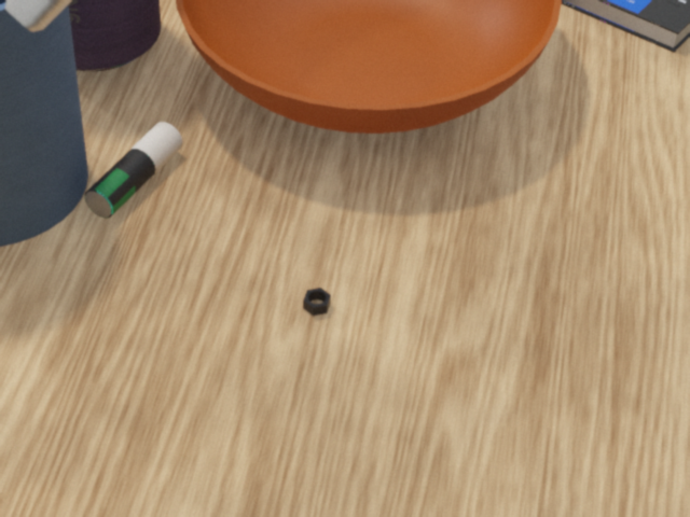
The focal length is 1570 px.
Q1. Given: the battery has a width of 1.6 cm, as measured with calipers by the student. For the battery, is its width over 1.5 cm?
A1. Yes.

